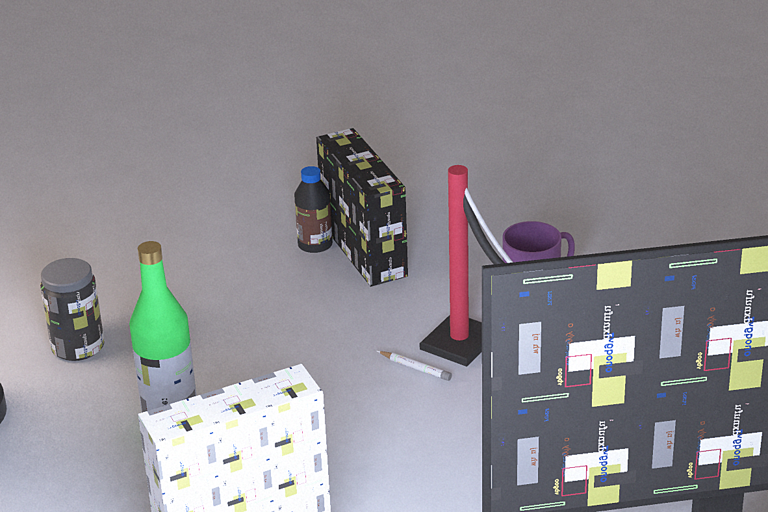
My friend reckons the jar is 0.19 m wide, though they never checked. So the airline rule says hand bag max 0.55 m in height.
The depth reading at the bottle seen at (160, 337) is 2.29 m.
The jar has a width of 0.08 m.
